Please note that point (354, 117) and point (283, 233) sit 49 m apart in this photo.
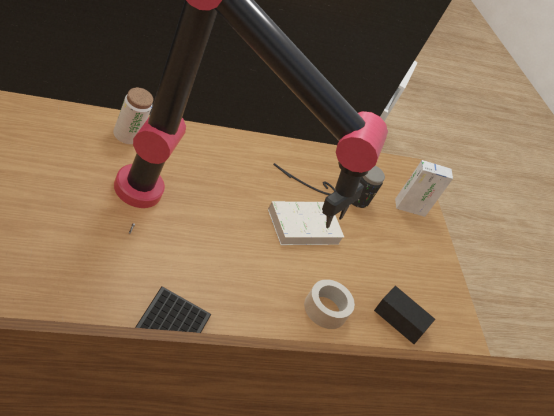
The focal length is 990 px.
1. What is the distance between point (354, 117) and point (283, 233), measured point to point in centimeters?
About 49 centimetres, going by the photo. Is 49 m a typo?
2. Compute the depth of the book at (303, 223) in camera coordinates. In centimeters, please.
251 centimetres
